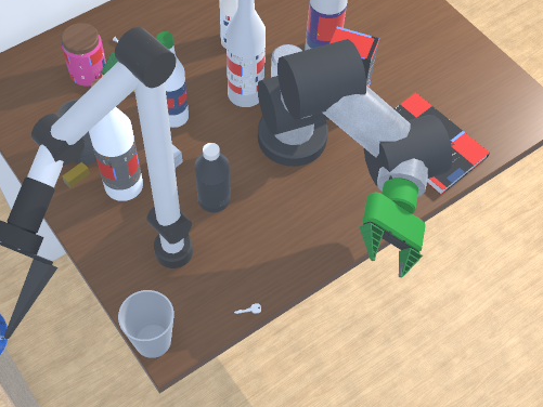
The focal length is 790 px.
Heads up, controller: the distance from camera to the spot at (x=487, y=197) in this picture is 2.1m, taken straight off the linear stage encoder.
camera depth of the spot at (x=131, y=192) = 1.2m
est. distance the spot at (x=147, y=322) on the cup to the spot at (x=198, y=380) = 0.7m
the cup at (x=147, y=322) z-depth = 1.1m
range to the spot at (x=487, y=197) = 2.1m
